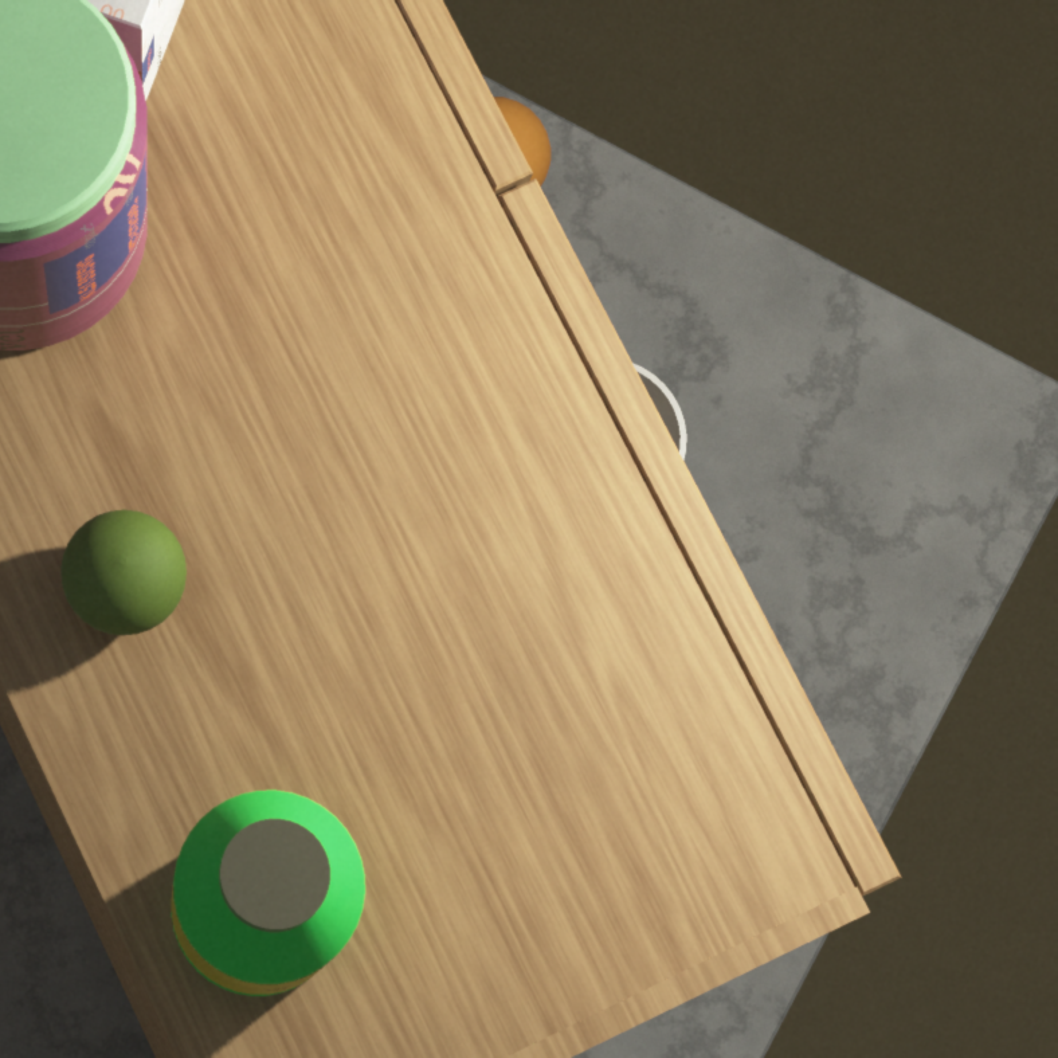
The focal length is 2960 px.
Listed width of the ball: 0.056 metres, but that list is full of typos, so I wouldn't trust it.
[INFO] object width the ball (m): 0.039
